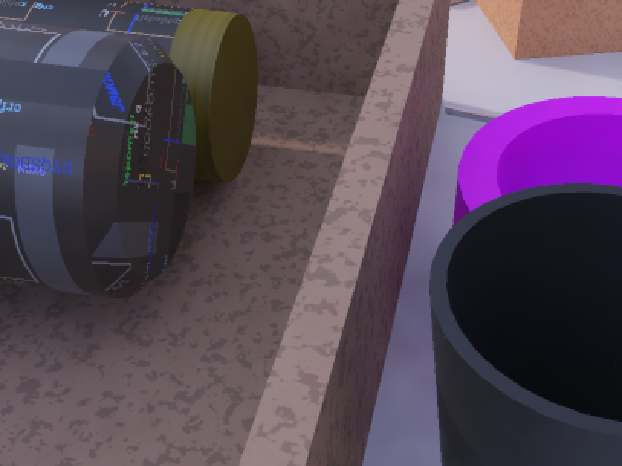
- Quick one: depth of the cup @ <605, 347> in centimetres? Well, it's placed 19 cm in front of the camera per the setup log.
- 19 cm
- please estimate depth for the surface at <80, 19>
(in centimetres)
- About 29 cm
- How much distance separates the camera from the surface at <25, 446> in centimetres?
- About 22.9 cm
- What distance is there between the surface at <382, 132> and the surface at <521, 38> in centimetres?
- About 19.4 cm
